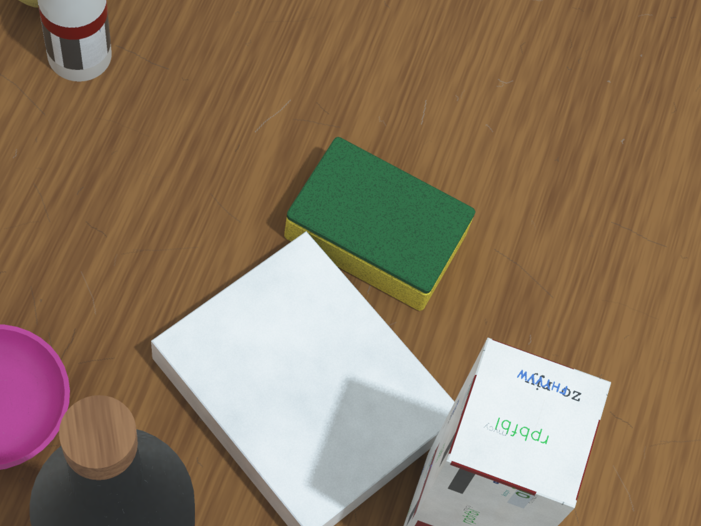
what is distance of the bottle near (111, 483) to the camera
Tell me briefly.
Depth: 597mm.
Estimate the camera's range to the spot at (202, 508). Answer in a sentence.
The depth is 874mm.
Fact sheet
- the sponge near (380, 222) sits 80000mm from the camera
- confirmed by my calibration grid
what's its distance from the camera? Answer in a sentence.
I think there's been a mix-up: it looks like 921mm, not 80000mm.
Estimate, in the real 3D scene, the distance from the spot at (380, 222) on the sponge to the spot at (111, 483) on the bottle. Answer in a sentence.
My estimate is 363mm.
